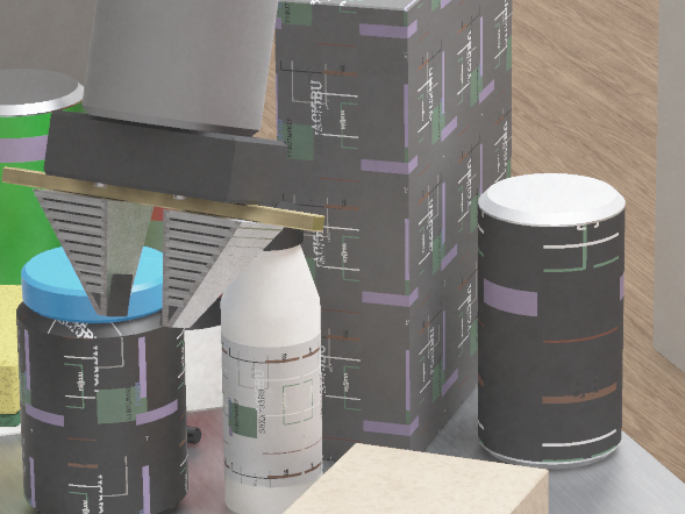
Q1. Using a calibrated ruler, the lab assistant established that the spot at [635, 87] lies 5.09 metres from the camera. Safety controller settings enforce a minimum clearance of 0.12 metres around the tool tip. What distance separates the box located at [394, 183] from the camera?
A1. 1.56 metres

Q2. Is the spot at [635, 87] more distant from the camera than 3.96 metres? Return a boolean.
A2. true

